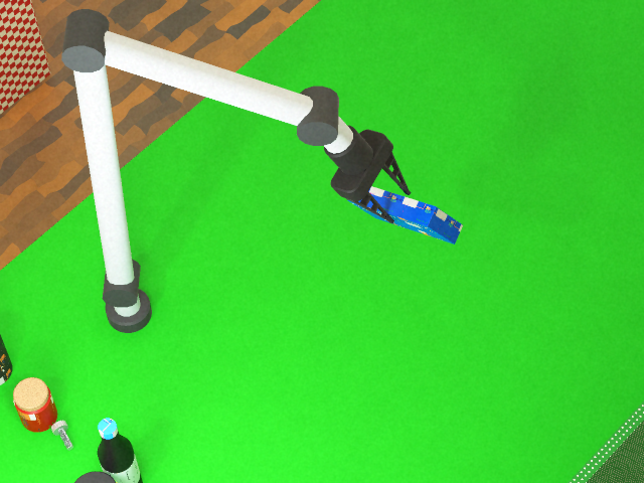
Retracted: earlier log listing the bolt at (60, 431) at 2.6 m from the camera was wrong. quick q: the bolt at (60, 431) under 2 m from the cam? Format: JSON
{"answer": false}
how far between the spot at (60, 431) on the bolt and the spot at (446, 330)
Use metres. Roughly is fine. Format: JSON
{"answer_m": 0.7}
